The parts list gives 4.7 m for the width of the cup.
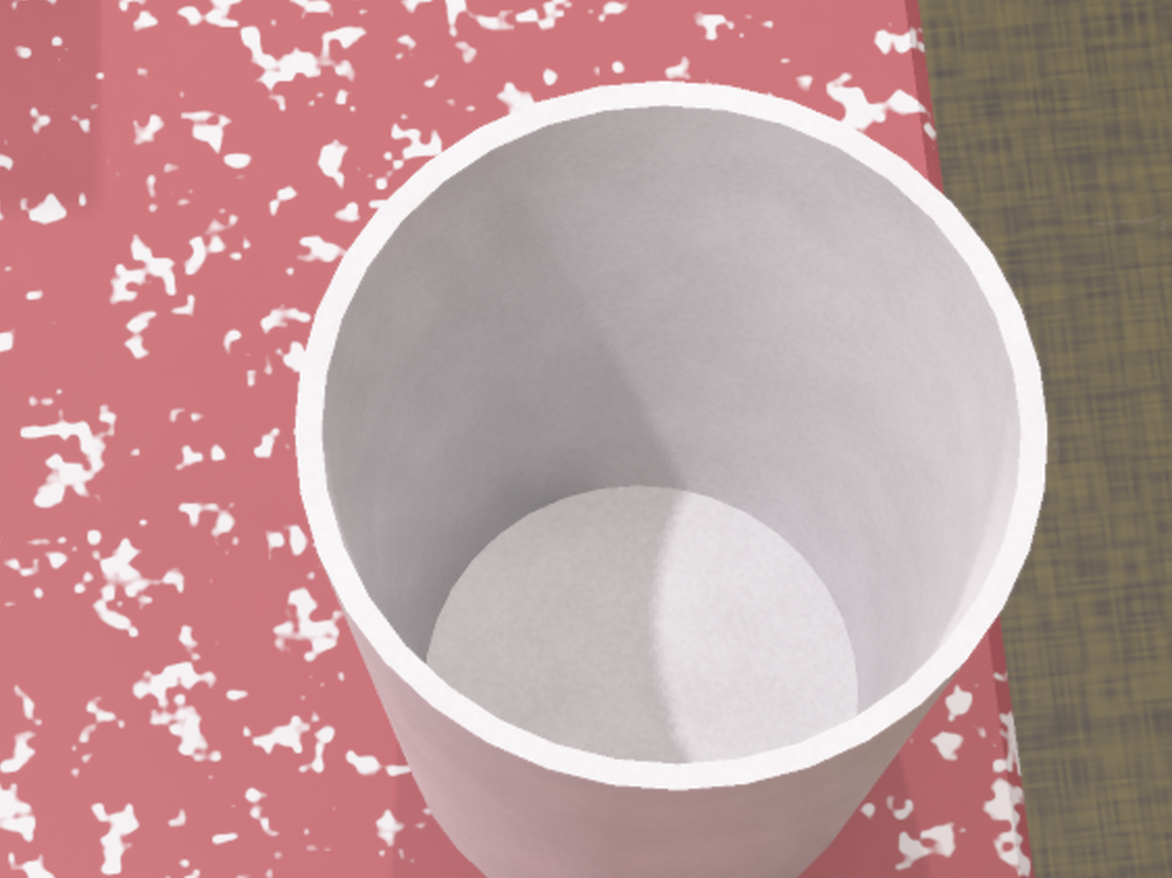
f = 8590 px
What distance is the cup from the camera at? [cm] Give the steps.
4.7 m can't be right, so I'll go by the picture.
Physical span ≈ 8.5 cm
Edge pixels: (344, 259), (937, 696)
Span in pixels = √((937 - 344)² + (696 - 259)²) = 737 px
Depth = focal length × physical span / span in pixels = 8590 × 8.5 / 737 = 99.1 cm
